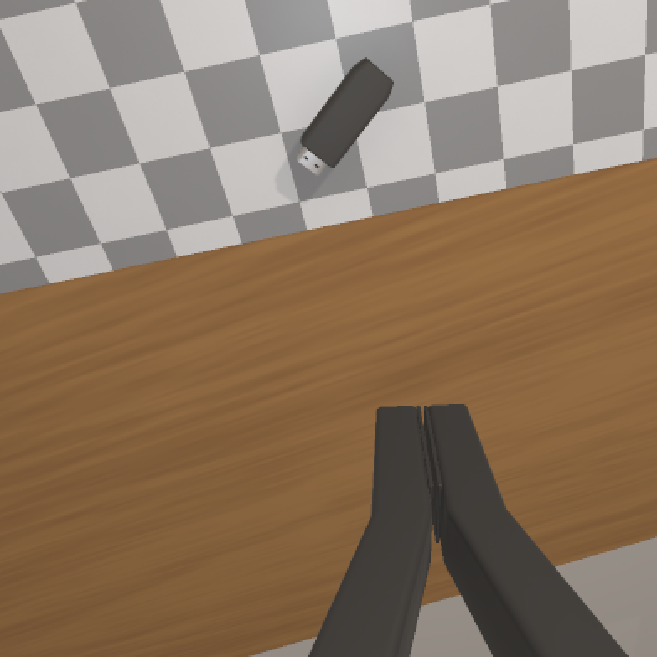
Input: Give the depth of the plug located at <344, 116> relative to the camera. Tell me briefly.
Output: 23.4 cm.
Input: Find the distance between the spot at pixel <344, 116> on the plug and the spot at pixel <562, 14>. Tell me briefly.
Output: roughly 9.5 cm
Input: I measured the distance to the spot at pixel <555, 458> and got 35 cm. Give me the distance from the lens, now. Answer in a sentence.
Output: No need to estimate: it's 35 cm.
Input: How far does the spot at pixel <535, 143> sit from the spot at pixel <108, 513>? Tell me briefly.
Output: 31.8 cm
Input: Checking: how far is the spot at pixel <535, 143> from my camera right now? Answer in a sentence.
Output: The camera is 25.4 cm from the spot at pixel <535, 143>.
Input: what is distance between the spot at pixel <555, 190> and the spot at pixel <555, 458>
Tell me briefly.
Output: Straight line: 16.9 cm.
